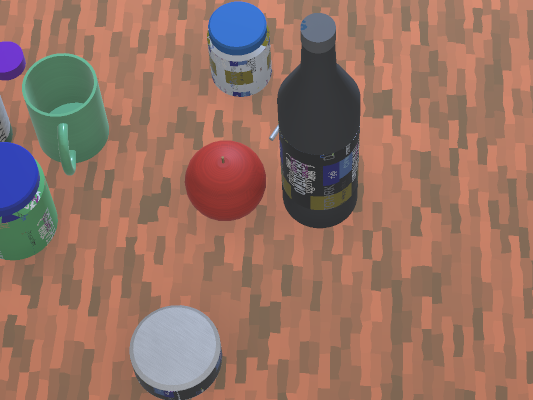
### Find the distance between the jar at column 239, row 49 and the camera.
1.47 meters

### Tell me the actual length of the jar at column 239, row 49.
0.1 meters

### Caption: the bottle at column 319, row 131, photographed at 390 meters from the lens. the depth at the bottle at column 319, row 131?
390 meters can't be right. It looks like about 1.3 meters.

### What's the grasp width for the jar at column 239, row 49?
0.06 meters

